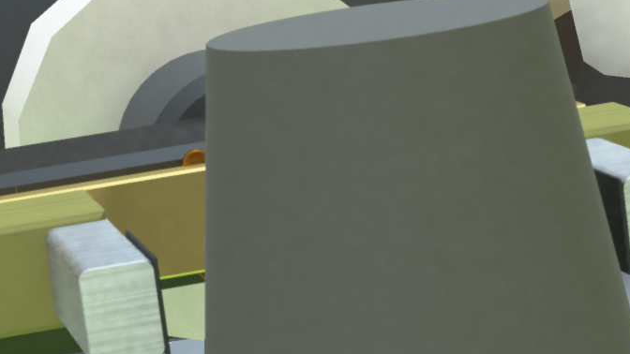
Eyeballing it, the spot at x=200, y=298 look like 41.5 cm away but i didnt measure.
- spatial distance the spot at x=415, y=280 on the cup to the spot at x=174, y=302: 19.5 cm
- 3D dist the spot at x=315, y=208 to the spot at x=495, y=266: 2.7 cm
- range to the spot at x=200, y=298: 57.1 cm
